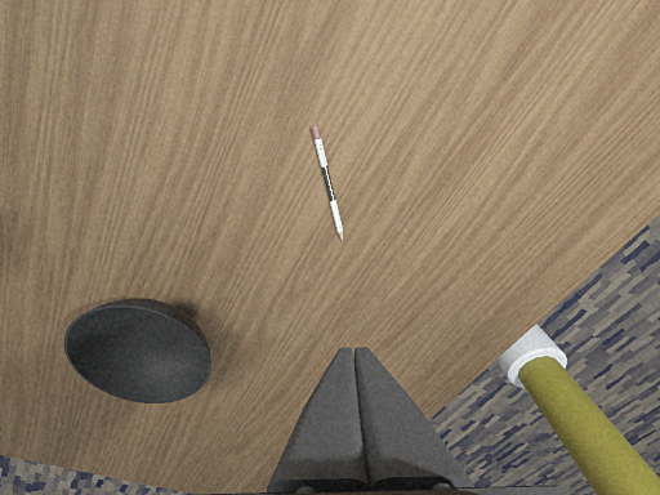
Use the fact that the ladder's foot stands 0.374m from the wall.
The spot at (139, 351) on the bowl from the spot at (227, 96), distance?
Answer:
0.369m.
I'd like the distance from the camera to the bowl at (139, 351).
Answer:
0.435m.
